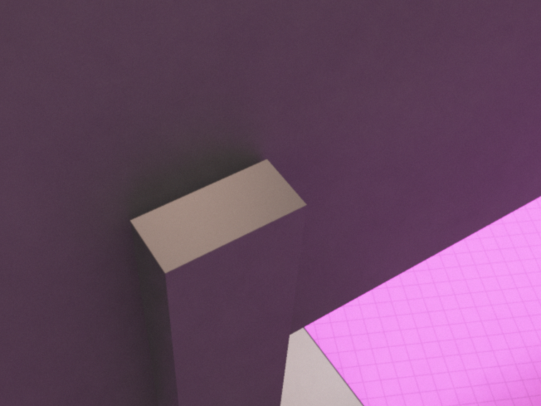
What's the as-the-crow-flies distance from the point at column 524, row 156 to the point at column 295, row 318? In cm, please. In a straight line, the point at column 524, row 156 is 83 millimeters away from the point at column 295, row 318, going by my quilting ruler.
8.3 centimetres
